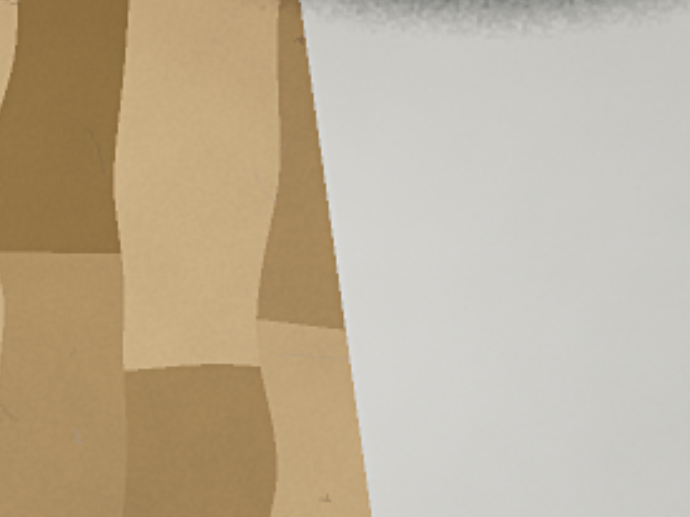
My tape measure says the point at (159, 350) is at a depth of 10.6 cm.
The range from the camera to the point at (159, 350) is 10.6 cm.
